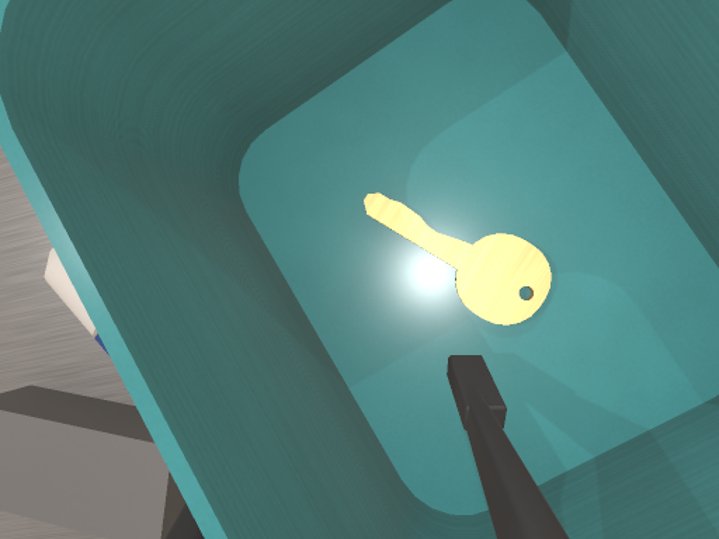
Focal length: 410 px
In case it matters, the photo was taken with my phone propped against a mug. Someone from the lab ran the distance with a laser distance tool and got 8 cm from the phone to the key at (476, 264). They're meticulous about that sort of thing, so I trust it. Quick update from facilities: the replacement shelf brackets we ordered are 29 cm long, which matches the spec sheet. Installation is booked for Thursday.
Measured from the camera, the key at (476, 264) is 8 cm away.
